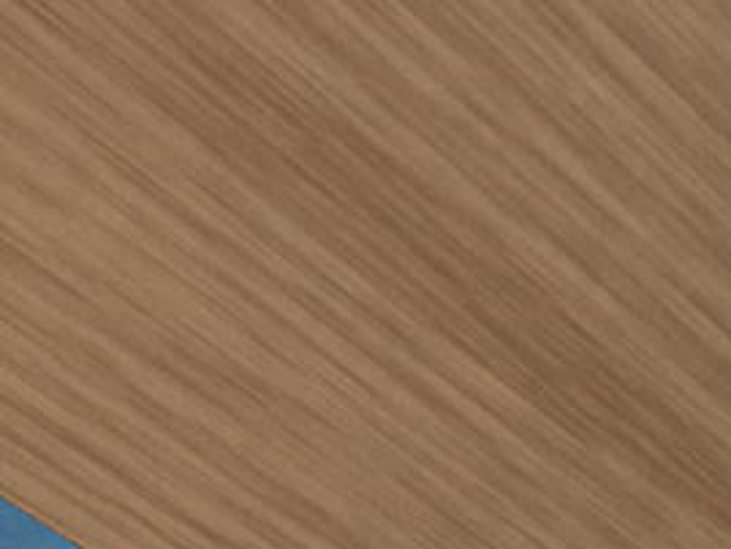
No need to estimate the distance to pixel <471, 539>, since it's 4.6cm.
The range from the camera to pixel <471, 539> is 4.6cm.
